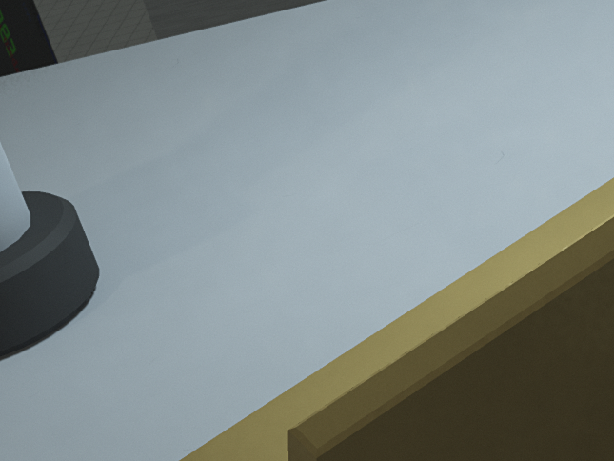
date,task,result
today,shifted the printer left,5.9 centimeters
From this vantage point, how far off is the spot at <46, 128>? Seen from the camera, the spot at <46, 128> lies at a depth of 108.2 centimeters.
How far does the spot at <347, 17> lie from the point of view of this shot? Relative to the camera, the spot at <347, 17> sits at a depth of 108.6 centimeters.
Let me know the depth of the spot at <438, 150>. The camera sees the spot at <438, 150> at a depth of 91.3 centimeters.
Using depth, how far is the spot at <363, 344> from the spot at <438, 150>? Measured in 3D, the distance from the spot at <363, 344> to the spot at <438, 150> is 17.2 centimeters.
